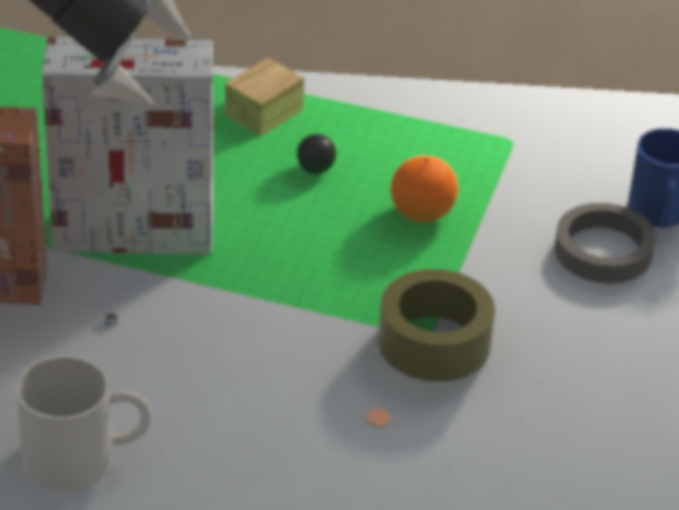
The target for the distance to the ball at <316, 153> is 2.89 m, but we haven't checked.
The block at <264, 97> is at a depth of 2.41 m.
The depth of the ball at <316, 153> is 2.35 m.
